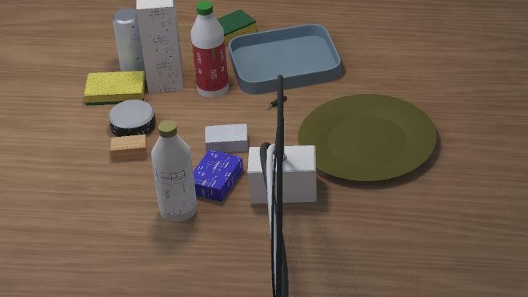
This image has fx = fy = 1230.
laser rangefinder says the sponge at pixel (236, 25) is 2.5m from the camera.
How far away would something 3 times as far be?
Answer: That would be 7.5m.
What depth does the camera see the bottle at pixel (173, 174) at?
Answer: The depth is 2.02m.
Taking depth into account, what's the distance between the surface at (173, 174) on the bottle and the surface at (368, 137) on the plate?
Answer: It comes to 0.4m.
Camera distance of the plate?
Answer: That's 2.24m.
